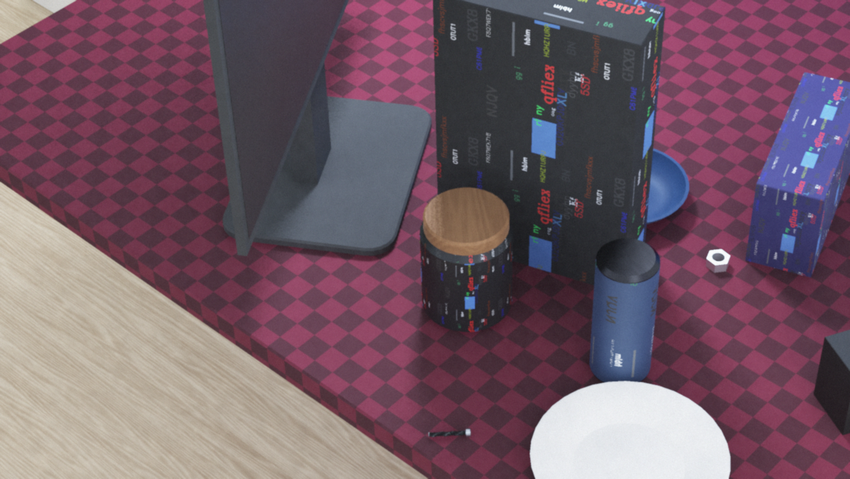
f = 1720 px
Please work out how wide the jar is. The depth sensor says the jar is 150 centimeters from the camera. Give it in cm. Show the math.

Distance from the camera = 150.0 cm (as stated)
Endpoints: (421, 259), (512, 259)
Span in the image = 512 - 421 = 91 px
Real span = distance from the camera × span in the image / focal length = 150.0 × 91 / 1720 = 7.9 cm
